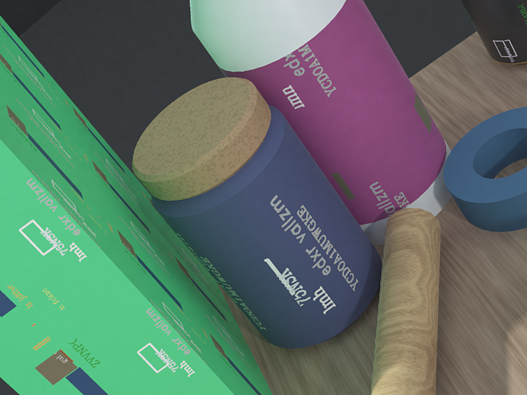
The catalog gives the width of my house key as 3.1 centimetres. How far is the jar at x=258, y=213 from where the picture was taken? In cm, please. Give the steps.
True size ~ 6.5 cm
Opposite edges: (202, 264), (318, 166)
Apparent size = sqrt((318 - 202)**2 + (264 - 166)**2) = 152 px
Focal length ~ 990 px
Distance from the camera = focal length * true size / apparent size = 990 * 6.5 / 152 = 42.3 cm
